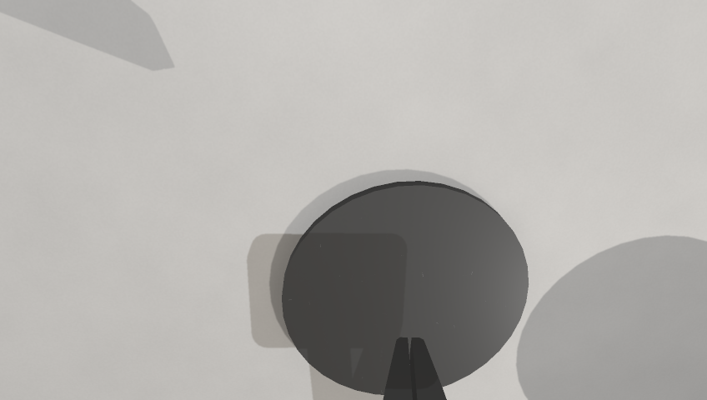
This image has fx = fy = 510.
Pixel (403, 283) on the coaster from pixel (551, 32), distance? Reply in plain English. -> Measured in 3D, the distance from pixel (403, 283) on the coaster to pixel (551, 32) is 3.8 in.
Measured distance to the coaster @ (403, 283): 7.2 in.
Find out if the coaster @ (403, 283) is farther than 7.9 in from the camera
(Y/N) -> N
